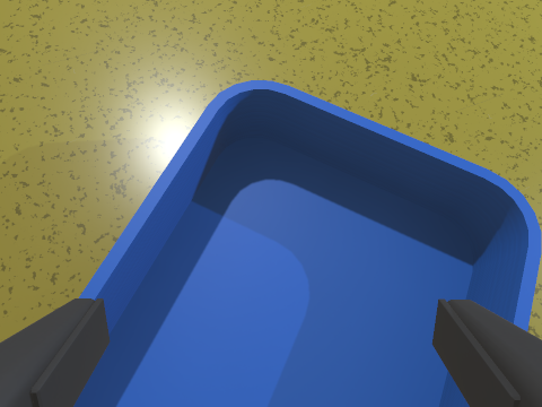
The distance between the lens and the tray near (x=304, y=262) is 17.5 centimeters.
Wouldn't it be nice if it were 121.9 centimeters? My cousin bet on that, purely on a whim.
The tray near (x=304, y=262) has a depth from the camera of 17.5 centimeters.
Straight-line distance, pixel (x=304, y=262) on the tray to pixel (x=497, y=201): 7.9 centimeters.
